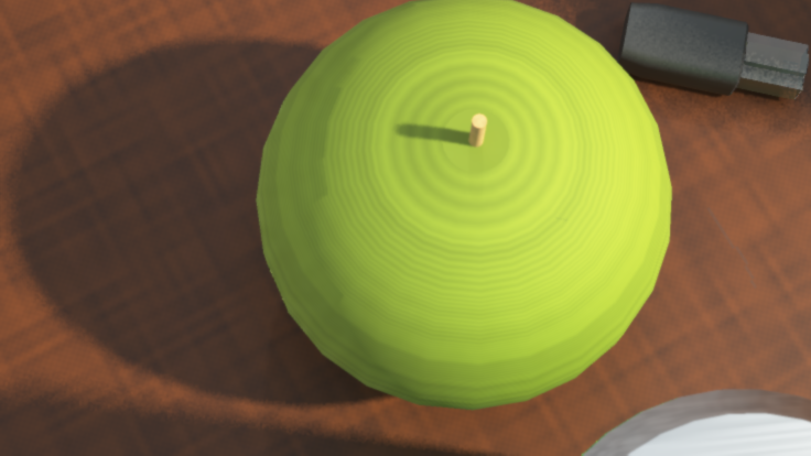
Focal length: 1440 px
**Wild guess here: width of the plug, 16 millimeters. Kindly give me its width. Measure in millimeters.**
Roughly 18 millimeters

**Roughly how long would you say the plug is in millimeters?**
Roughly 44 millimeters

